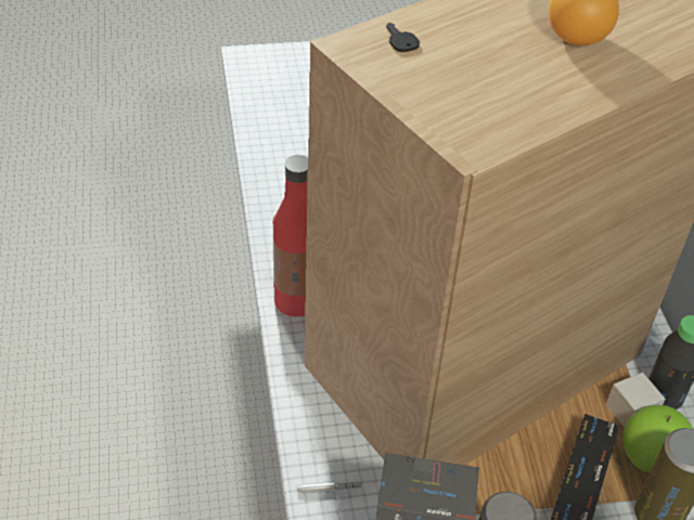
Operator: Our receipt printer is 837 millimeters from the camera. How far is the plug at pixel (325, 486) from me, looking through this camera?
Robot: Approximately 1123 millimeters
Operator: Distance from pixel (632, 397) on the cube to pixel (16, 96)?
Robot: Approximately 2084 millimeters
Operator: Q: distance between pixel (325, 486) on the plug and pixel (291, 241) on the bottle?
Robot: Approximately 286 millimeters
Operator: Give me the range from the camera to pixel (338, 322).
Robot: Approximately 1109 millimeters
